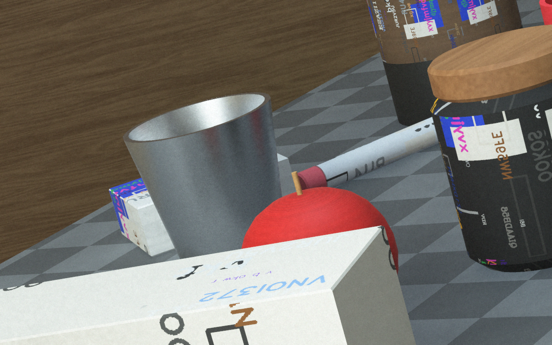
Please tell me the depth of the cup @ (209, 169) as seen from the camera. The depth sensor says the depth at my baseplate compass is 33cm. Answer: Around 101cm.
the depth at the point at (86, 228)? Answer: Around 121cm.
